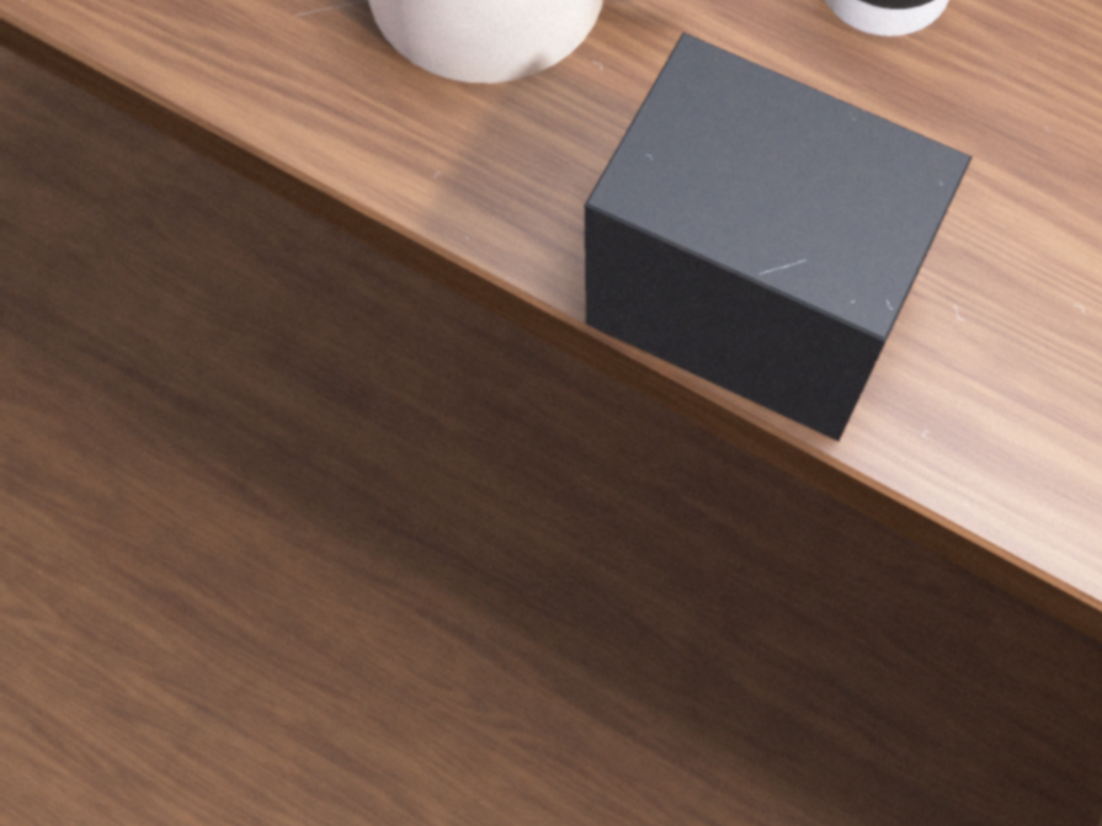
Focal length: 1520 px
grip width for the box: 9 cm
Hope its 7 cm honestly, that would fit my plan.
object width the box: 9 cm
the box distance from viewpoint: 40 cm
